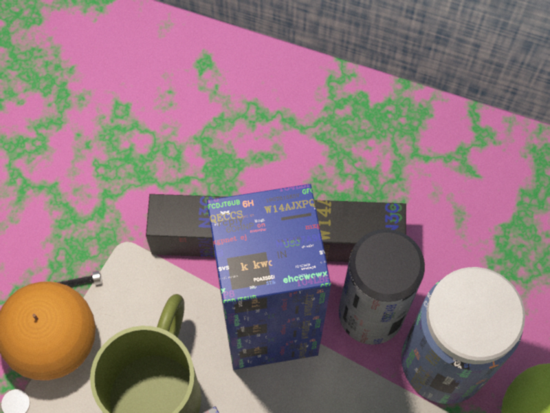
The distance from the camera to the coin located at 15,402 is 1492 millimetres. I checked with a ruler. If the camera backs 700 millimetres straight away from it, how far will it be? 2192 millimetres
